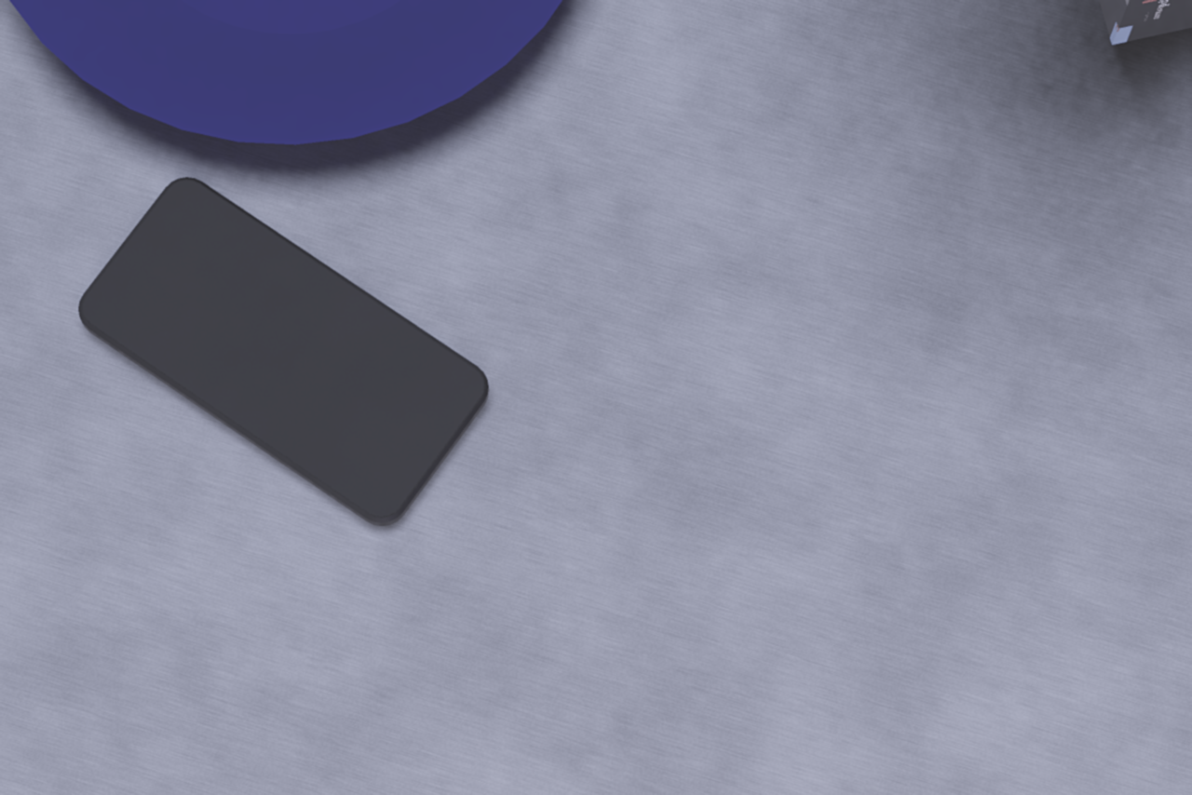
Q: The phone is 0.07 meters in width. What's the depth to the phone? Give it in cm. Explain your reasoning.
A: Actual size ≈ 7.0 cm (your figure)
Endpoints: (230, 427), (336, 272)
Apparent size = √((336 - 230)² + (427 - 272)²) = 188 px
Focal length ≈ 3620 px
Distance from the camera = focal length · actual size / apparent size = 3620 · 7.0 / 188 = 134.8 cm
